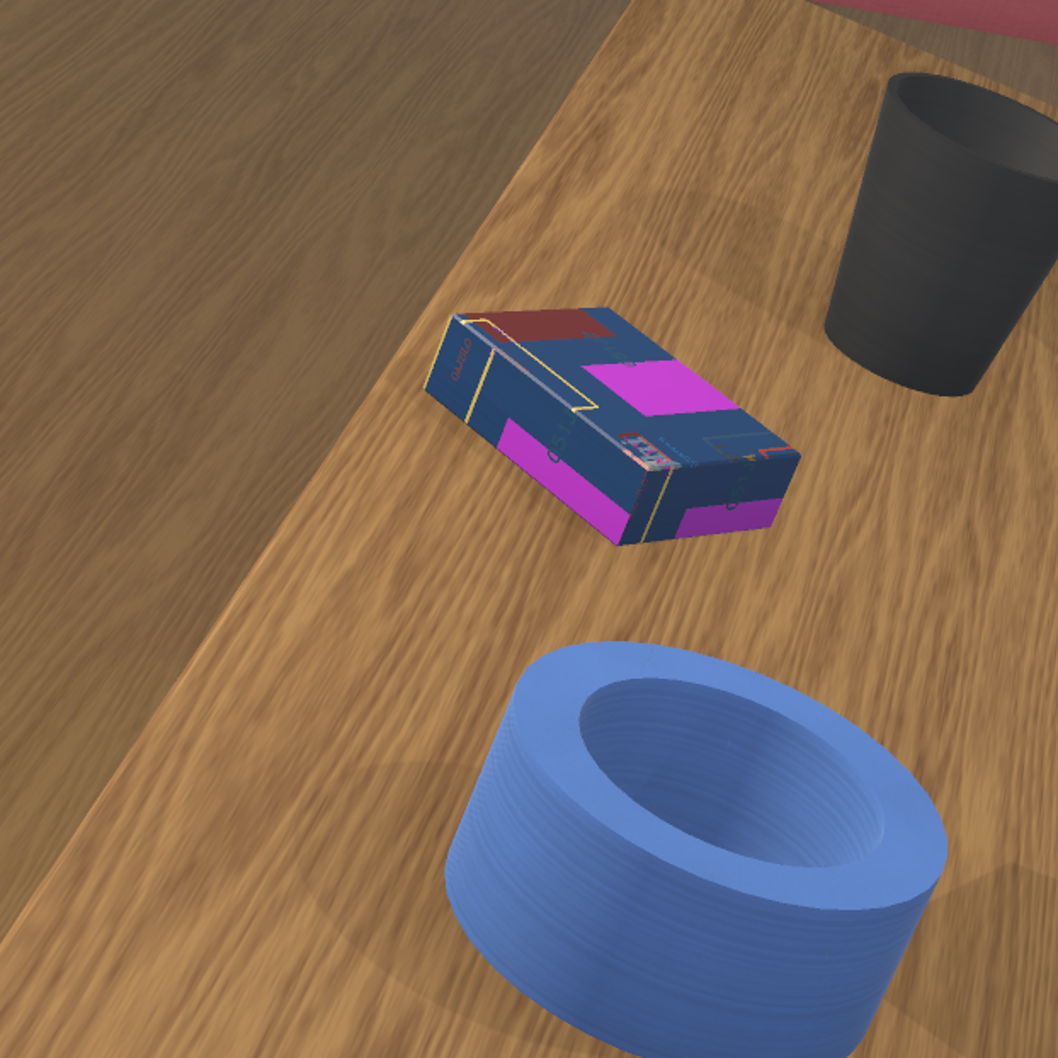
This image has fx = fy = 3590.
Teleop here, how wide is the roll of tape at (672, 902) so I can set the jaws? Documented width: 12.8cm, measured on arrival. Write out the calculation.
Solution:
True span = 12.8 cm (as stated)
Answer: 12.8 cm
